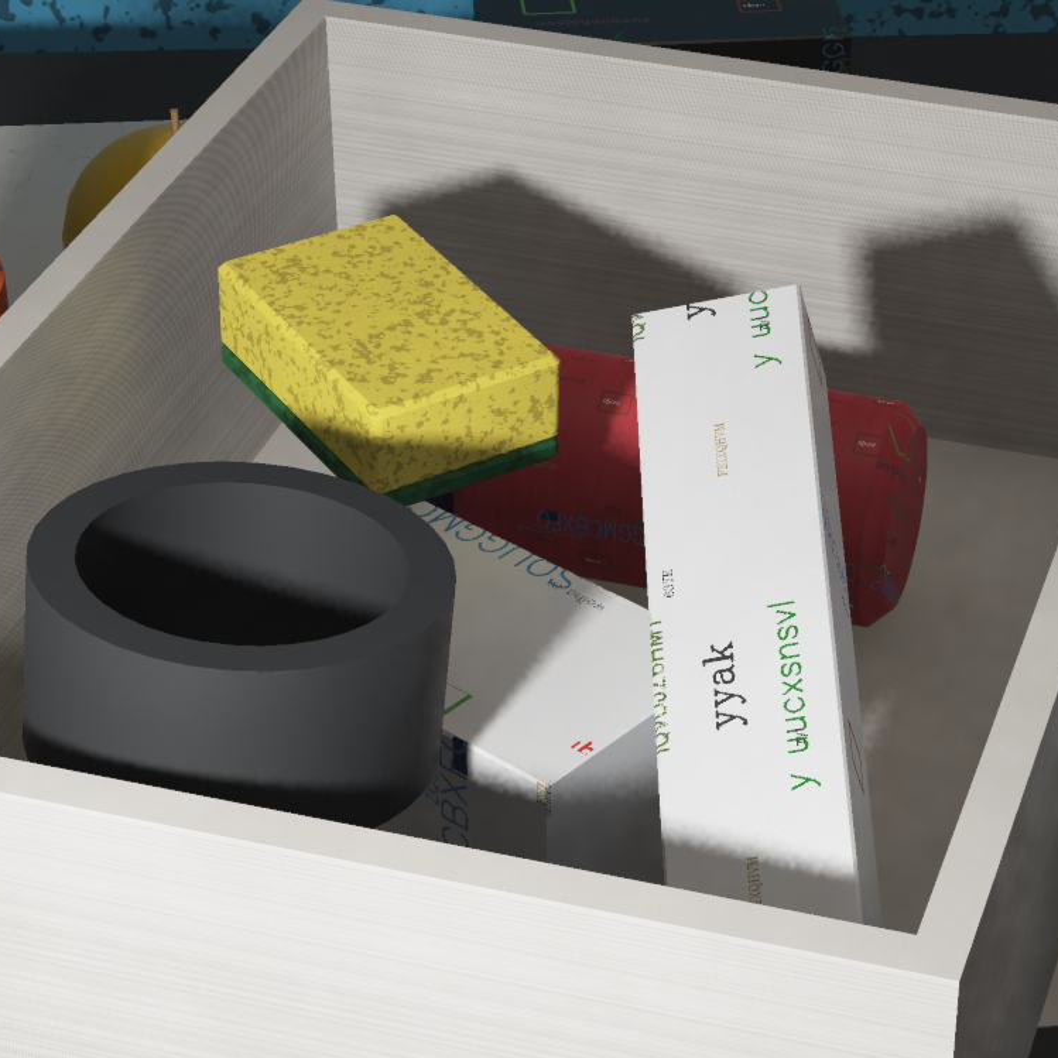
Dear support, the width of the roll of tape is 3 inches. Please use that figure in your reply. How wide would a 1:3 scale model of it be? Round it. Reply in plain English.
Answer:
That comes to 1 inch.
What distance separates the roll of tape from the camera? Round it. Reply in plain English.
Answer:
It's 25 inches away.
